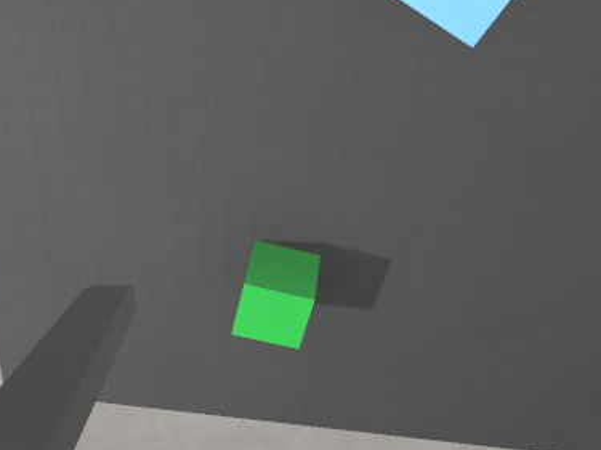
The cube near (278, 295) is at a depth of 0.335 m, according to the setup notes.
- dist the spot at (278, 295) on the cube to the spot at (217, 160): 0.068 m
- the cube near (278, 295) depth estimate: 0.335 m
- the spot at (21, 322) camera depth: 0.409 m
